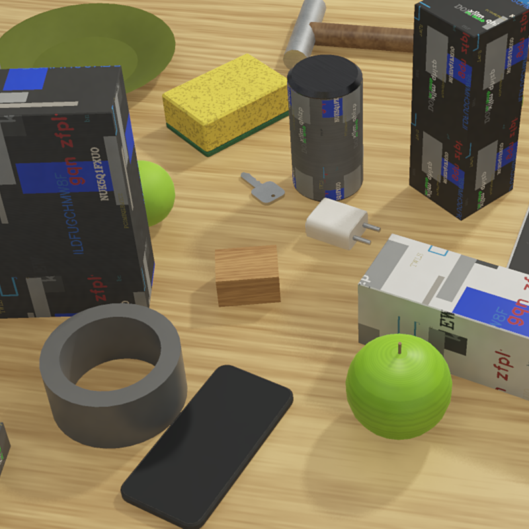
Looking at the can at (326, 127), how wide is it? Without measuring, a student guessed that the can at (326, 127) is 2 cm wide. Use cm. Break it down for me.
Distance ≈ 102.9 cm
Edge pixels: (289, 127), (362, 127)
Apparent span = 362 - 289 = 73 px
Focal length ≈ 1170 px
Physical span = distance · apparent span / focal length = 102.9 · 73 / 1170 = 6.4 cm
